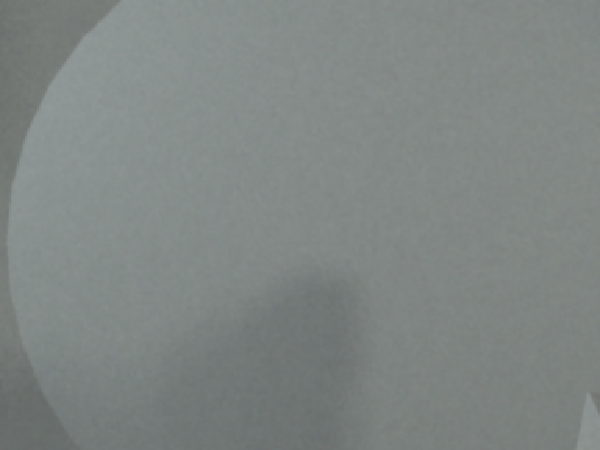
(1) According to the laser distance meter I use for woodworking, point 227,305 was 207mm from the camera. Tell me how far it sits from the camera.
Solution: 207mm
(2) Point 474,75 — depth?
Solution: about 192mm
